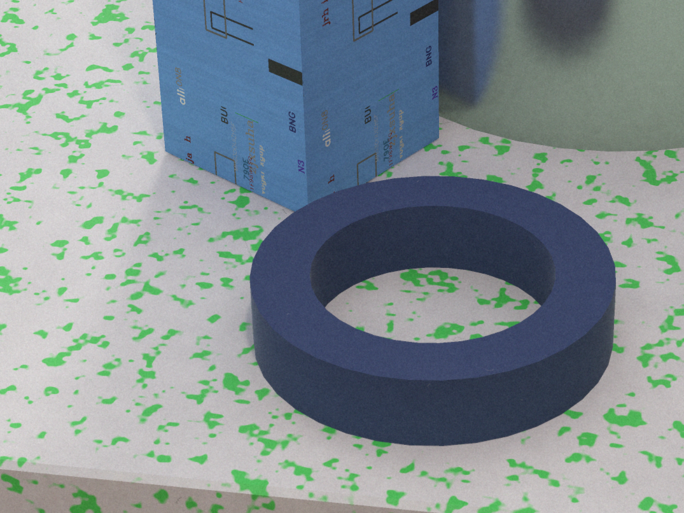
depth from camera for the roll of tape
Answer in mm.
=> around 645 millimeters
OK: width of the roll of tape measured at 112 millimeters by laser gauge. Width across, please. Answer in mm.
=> 112 millimeters
